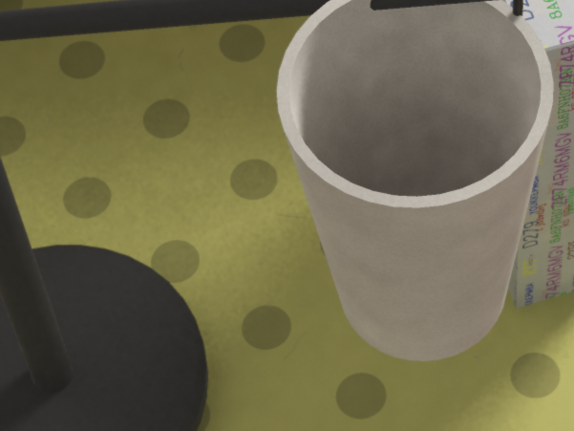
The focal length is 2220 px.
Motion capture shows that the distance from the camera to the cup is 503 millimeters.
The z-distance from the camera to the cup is 503 millimeters.
